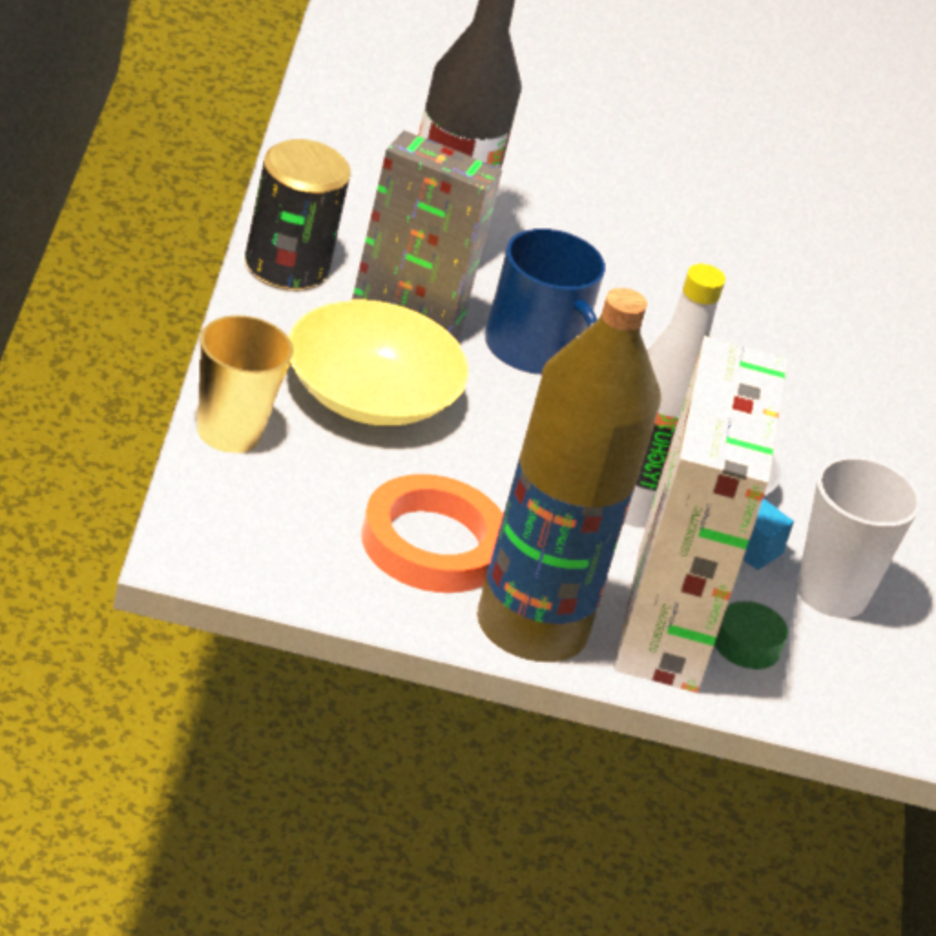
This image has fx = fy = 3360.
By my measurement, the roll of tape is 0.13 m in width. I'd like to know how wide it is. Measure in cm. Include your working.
Physical size ≈ 13.0 cm (from the question)
Answer: 13.0 cm
